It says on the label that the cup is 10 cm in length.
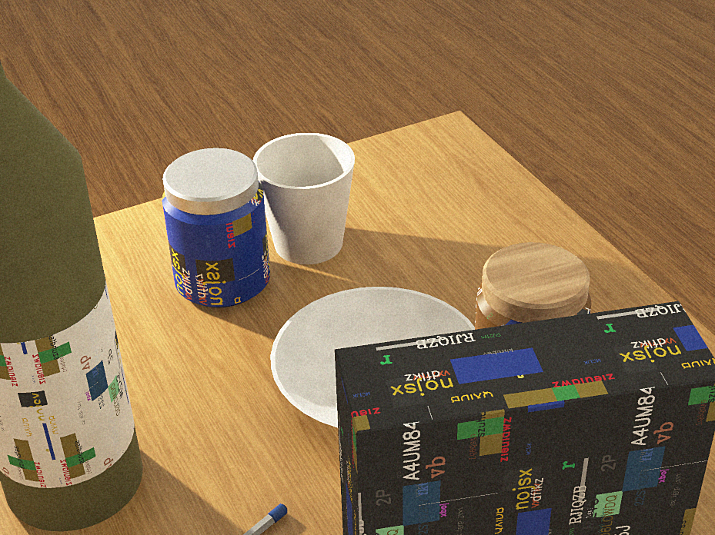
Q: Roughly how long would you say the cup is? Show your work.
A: Real size = 10.0 cm (given)
There's nothing to calculate: the length is 10.0 cm.
